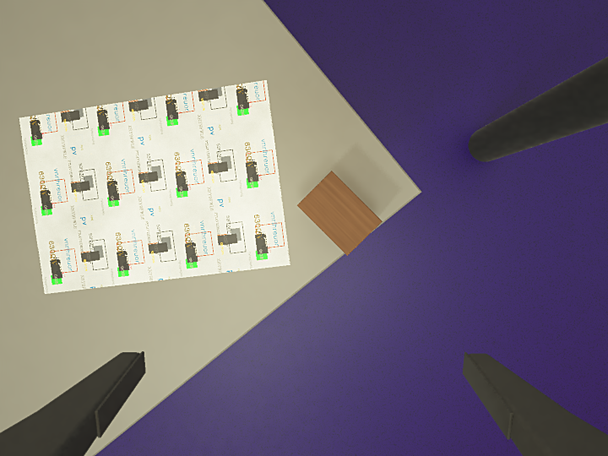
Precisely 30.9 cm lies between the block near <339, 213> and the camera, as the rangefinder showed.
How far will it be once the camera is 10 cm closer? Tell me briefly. It works out to 20.9 cm.
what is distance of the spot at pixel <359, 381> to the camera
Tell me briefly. That's 88.9 cm.
